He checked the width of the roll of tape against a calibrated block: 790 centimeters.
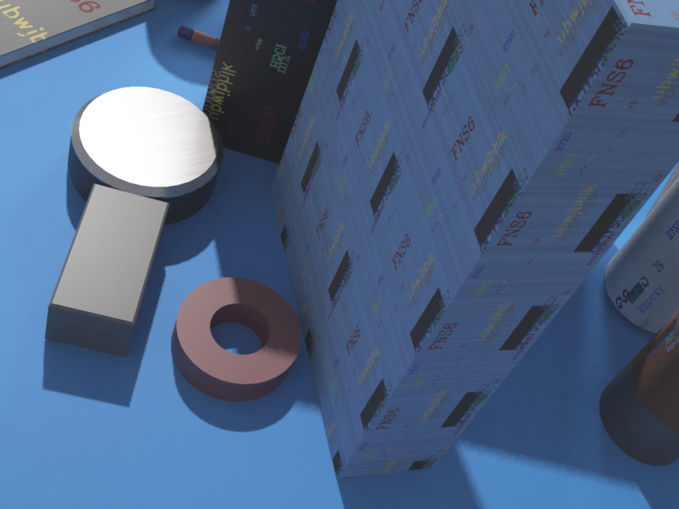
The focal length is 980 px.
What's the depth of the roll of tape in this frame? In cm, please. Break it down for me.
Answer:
790 centimeters can't be right, so I'll go by the picture.
Physical span ≈ 6.5 cm
Endpoints: (175, 322), (296, 357)
Apparent span = √((296 − 175)² + (357 − 322)²) = 126 px
Distance = focal length × physical span / apparent span = 980 × 6.5 / 126 = 50.6 cm
